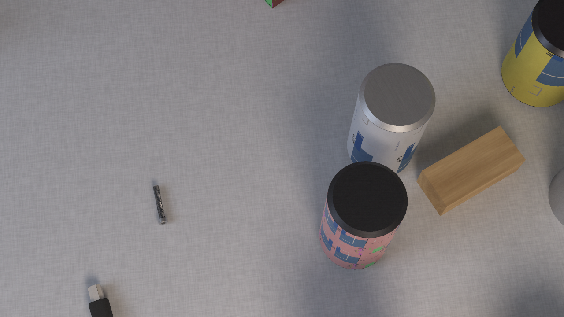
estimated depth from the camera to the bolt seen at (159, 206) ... 75.4 cm
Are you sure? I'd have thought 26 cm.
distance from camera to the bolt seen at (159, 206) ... 75.4 cm
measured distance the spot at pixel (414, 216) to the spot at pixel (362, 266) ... 7.7 cm
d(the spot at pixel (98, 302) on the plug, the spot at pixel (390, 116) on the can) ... 31.1 cm
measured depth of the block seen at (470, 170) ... 74.6 cm
